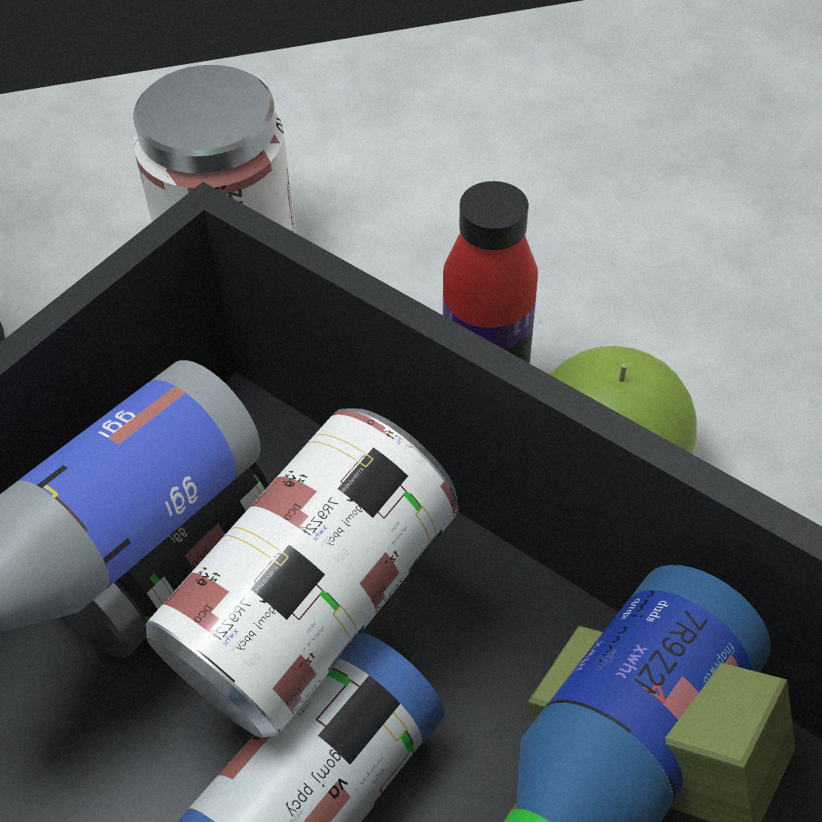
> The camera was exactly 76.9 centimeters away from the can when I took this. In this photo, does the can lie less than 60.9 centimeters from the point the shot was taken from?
nope
